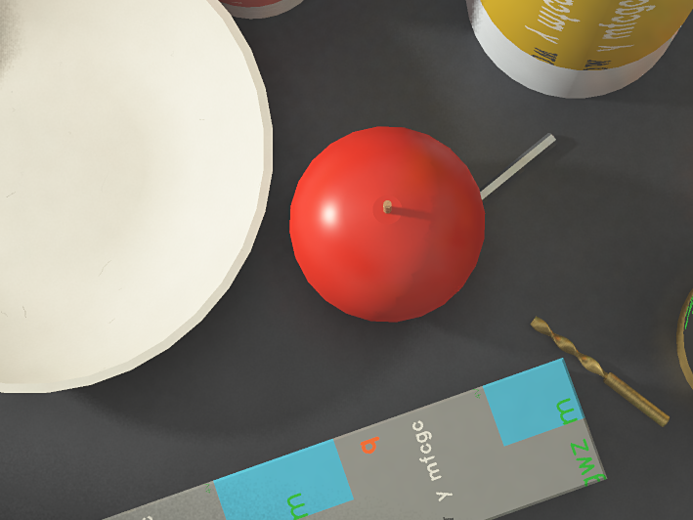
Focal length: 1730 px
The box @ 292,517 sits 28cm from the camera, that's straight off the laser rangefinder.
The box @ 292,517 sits 28cm from the camera.
